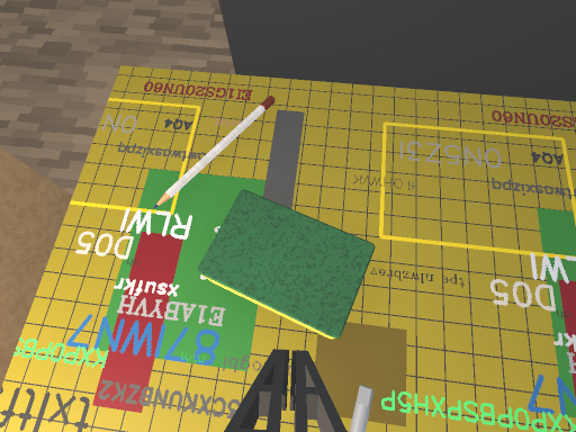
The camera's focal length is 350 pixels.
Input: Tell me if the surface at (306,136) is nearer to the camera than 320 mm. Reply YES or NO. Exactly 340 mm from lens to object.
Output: NO
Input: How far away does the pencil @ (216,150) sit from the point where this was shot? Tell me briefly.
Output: The camera is 328 mm from the pencil @ (216,150).
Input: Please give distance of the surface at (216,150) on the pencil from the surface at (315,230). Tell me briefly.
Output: It comes to 134 mm.
